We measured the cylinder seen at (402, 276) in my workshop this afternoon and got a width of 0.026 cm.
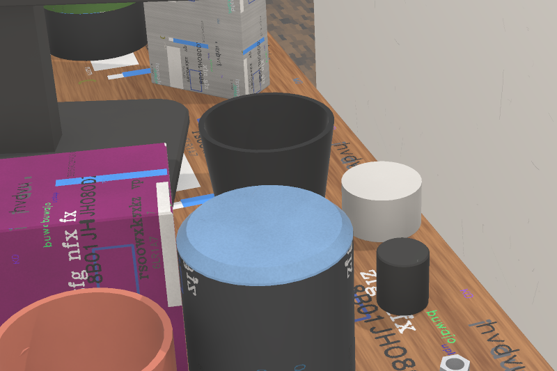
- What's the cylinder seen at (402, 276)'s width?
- 0.026 cm can't be right. It looks like about 0.026 m.
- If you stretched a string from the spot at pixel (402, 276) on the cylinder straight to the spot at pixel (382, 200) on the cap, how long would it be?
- 0.07 m.
